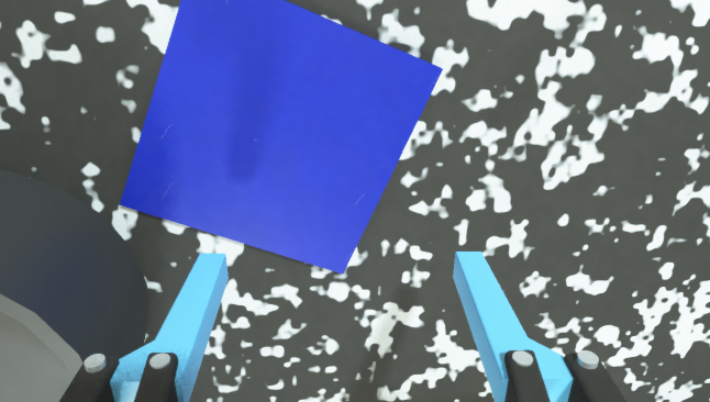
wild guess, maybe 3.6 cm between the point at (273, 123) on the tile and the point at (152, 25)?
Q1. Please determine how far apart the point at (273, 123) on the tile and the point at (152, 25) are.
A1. 4.8 cm.

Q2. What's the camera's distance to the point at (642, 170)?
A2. 21 cm.

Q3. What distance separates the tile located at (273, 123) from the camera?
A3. 18.1 cm.

